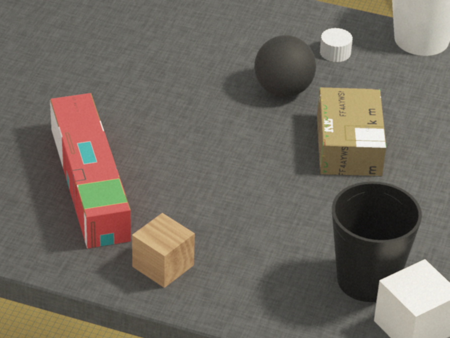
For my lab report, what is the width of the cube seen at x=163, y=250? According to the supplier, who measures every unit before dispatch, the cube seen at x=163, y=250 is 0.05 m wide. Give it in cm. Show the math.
Physical size ~ 5.0 cm (from the question)
There's nothing to calculate: the width is 5.0 cm.
